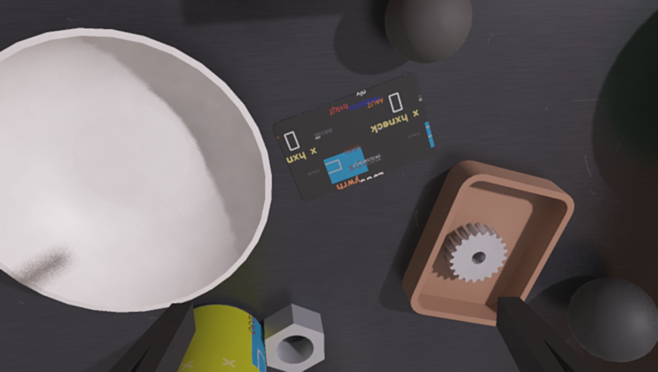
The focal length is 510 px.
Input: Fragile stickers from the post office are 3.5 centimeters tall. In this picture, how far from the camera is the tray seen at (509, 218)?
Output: 33.7 centimeters
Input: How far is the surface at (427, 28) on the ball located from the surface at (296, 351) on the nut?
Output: 23.1 centimeters
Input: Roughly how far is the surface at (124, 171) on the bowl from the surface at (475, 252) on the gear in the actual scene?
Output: 21.9 centimeters
